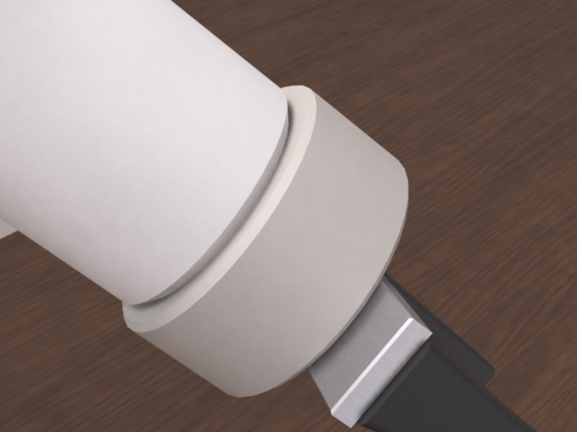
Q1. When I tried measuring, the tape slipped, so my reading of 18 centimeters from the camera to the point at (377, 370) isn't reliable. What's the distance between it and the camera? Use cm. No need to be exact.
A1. 21 centimeters

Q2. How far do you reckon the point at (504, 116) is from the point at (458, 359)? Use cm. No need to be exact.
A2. 228 centimeters

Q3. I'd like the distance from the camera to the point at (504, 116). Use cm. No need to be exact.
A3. 253 centimeters

